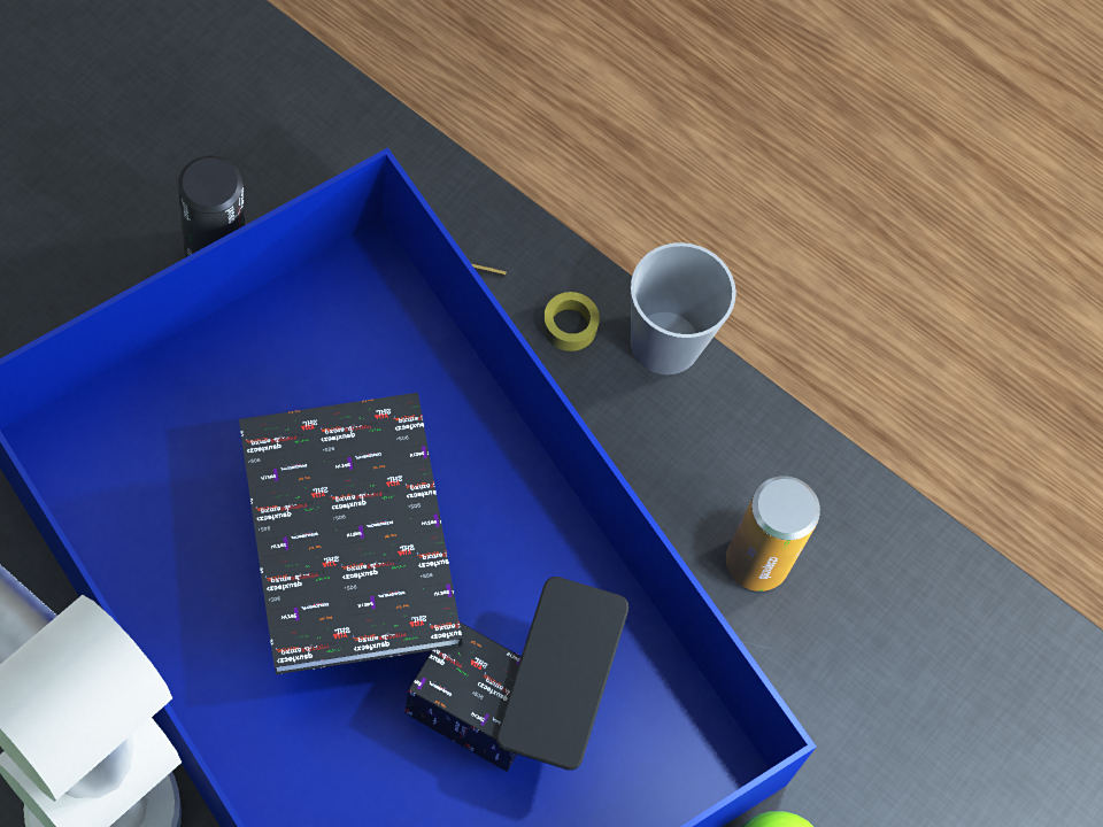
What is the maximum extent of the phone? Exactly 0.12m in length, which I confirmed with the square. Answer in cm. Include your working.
True size ≈ 12.0 cm, as given
Answer: 12.0 cm
